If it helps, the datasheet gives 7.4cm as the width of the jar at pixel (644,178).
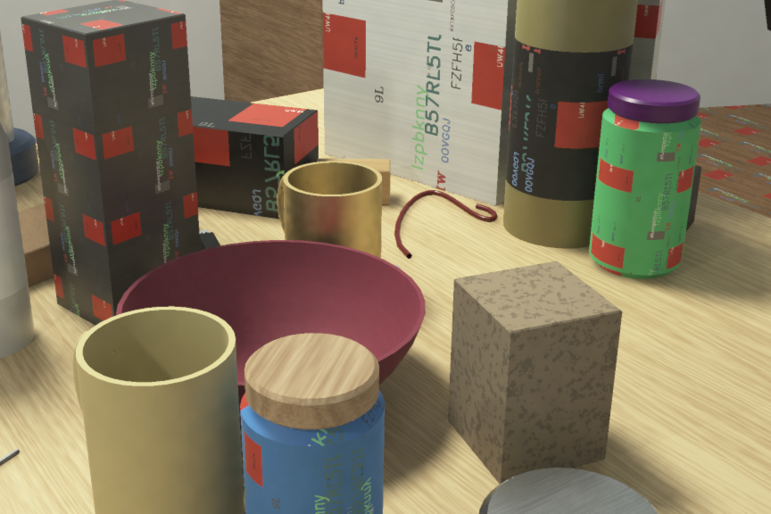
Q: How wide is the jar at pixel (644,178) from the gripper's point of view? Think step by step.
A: Physical span: about 7.4 cm (given)
No estimate is needed, so the answer is 7.4 cm.
